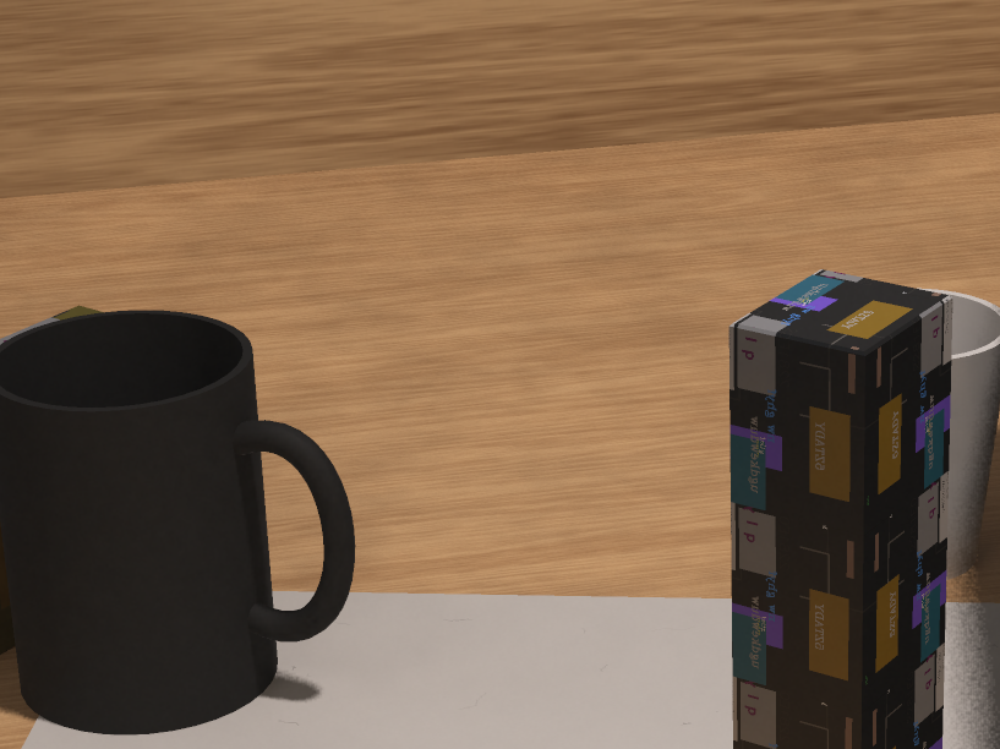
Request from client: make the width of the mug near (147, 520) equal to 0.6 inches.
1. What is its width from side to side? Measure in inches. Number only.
4.3
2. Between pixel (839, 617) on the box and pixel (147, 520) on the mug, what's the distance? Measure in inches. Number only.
10
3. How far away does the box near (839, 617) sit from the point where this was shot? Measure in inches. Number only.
30.9
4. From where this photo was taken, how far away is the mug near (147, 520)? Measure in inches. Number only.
36.6
